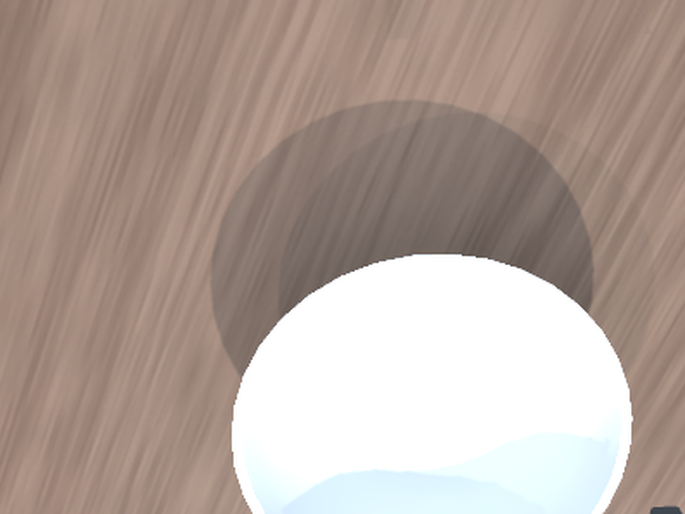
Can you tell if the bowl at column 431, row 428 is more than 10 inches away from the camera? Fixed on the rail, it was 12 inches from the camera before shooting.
Yes.
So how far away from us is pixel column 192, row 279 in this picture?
Approximately 11 inches.
